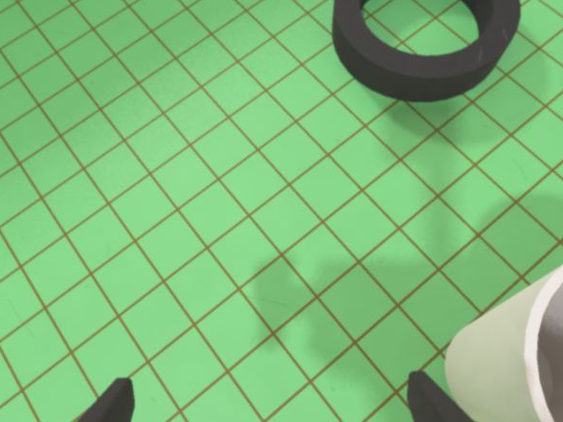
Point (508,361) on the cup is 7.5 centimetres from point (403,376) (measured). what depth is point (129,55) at About 22.7 centimetres
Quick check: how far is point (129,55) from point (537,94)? About 19.9 centimetres
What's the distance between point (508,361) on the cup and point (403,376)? 7.5 centimetres
